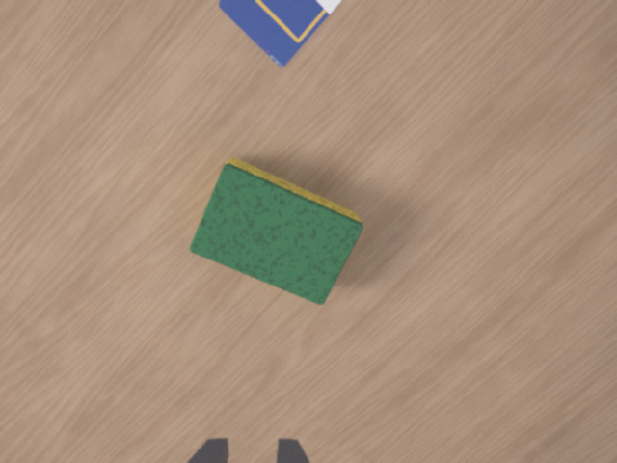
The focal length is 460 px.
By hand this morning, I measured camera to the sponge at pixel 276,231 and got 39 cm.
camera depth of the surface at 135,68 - 38.7 cm
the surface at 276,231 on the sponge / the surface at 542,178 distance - 25.4 cm
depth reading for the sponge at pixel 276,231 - 39 cm
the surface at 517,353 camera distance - 48.3 cm
